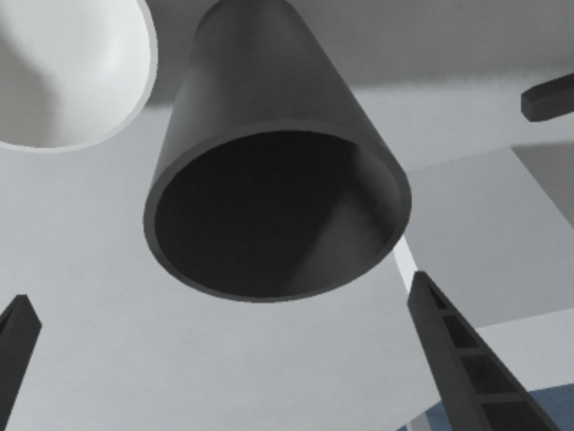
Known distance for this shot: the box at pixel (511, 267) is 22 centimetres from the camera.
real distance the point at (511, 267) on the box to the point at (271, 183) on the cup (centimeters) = 11.7
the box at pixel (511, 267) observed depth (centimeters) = 22
